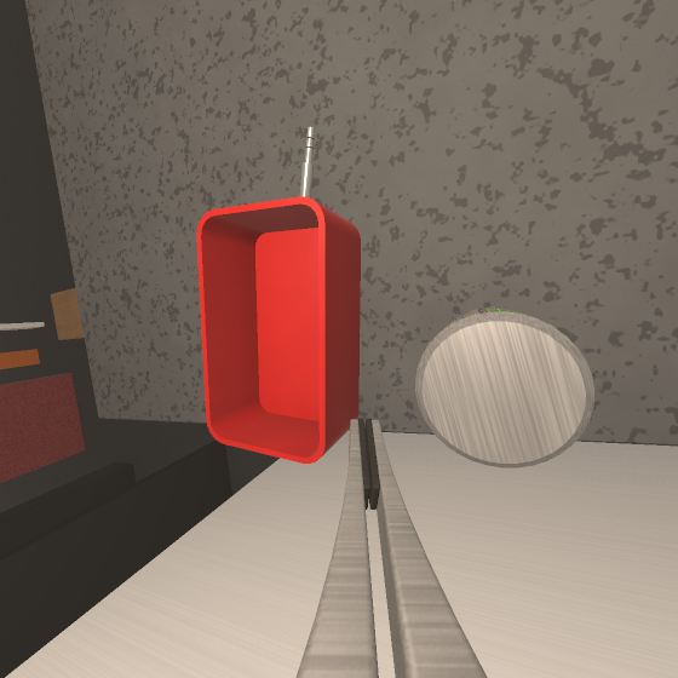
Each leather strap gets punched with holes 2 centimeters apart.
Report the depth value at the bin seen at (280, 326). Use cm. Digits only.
31.3

